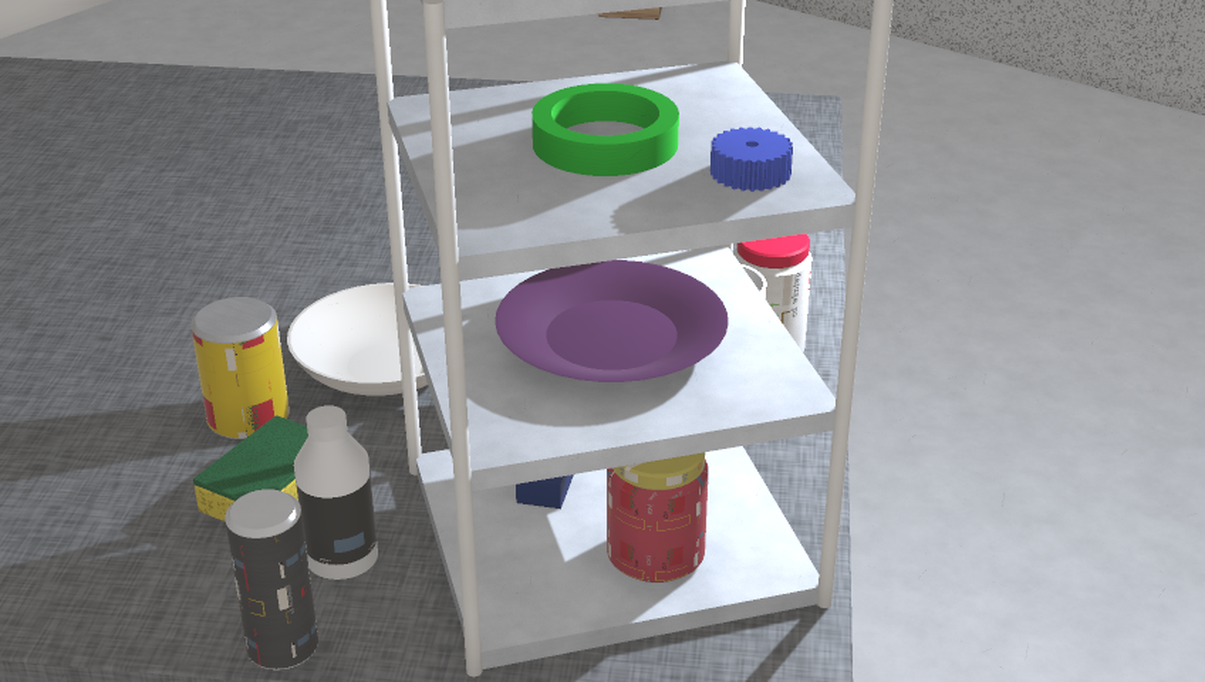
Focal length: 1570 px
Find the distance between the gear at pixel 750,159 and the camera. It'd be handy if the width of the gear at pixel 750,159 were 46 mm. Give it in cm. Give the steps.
Physical size ≈ 5.3 cm
Endpoints: (711, 159), (790, 159)
Apparent size = 790 − 711 = 79 px
Depth = focal length × physical size / apparent size = 1570 × 5.3 / 79 = 105.3 cm
